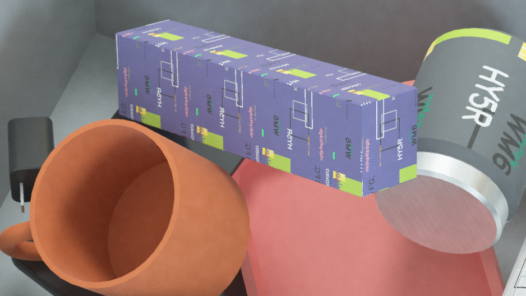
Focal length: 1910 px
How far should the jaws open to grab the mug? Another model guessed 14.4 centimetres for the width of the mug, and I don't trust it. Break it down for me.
Depth: about 98.0 cm
Opposite edges: (38, 174), (241, 264)
Size in pixels = sqrt((241 - 38)^2 + (264 - 174)^2) = 222 px
Real size = depth * size in pixels / focal length = 98.0 * 222 / 1910 = 11.4 cm
